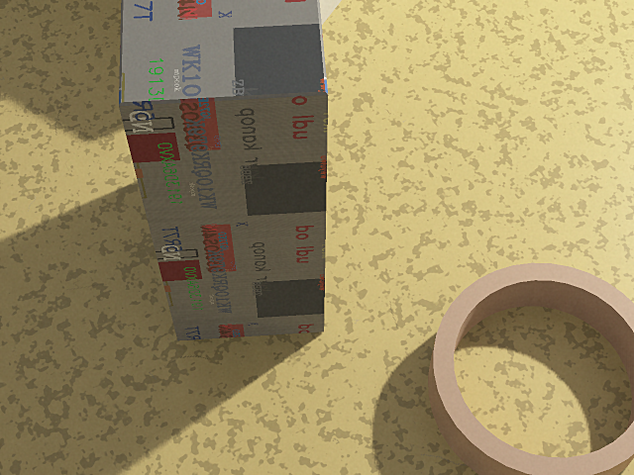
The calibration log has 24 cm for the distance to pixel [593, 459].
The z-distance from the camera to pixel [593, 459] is 24 cm.
